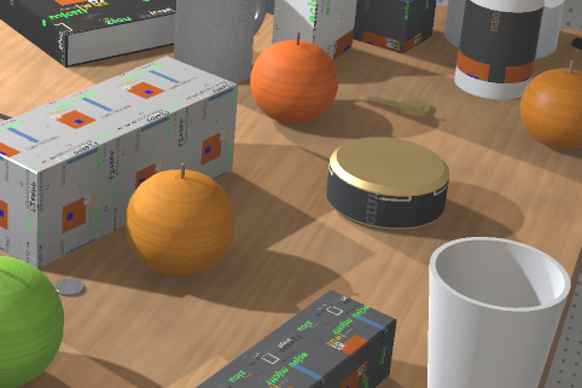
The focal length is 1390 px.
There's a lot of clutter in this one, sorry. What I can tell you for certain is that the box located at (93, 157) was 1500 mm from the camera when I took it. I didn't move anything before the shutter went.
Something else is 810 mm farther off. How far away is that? That comes to 2310 mm.
